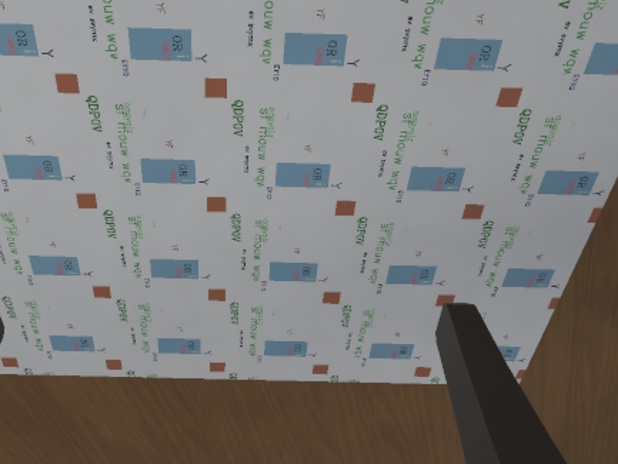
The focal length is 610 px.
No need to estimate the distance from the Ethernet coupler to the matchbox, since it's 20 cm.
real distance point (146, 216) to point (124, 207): 1 cm.
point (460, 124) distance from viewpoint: 23.3 cm.
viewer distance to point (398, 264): 27.8 cm.
